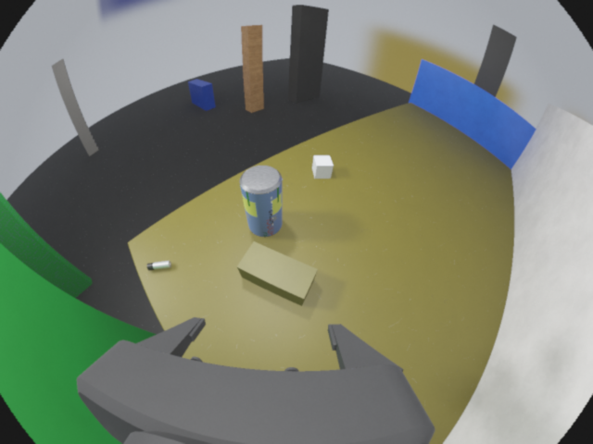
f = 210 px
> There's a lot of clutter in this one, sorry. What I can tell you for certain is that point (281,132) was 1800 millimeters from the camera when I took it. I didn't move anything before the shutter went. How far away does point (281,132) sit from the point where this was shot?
1800 millimeters, as you mentioned.
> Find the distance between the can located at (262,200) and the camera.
The camera is 306 millimeters from the can located at (262,200).
